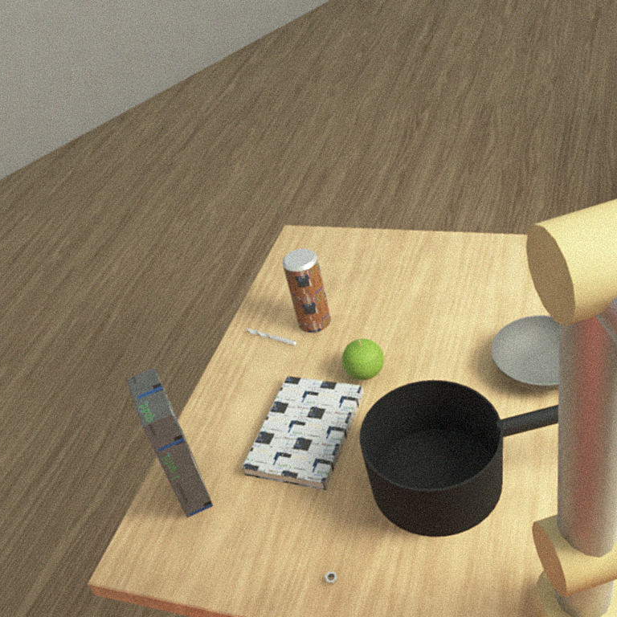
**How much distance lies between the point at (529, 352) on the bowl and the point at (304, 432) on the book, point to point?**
Around 34.3 cm.

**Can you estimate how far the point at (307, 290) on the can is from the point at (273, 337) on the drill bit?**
Around 10.9 cm.

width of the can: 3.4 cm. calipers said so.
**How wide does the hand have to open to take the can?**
3.4 cm.

